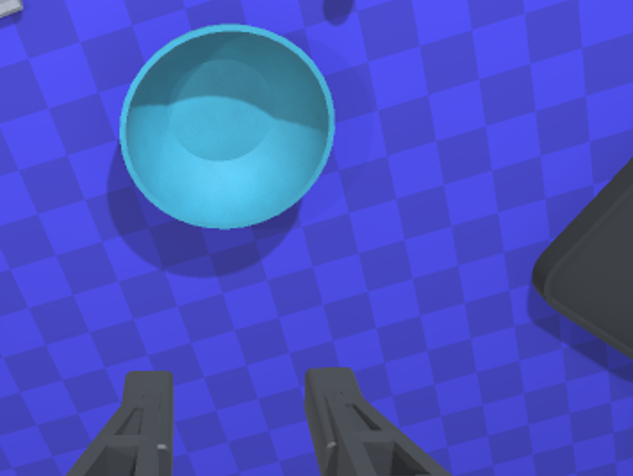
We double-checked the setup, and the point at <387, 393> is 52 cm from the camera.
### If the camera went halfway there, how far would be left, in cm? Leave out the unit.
26

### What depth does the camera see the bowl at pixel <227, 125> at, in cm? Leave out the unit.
40.3

